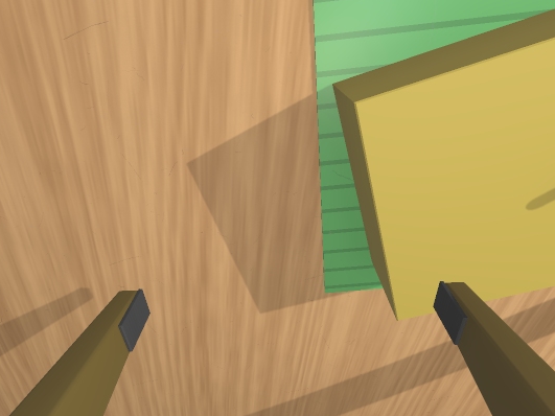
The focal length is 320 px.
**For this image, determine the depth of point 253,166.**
24.6 cm

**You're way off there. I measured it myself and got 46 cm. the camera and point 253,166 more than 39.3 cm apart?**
yep

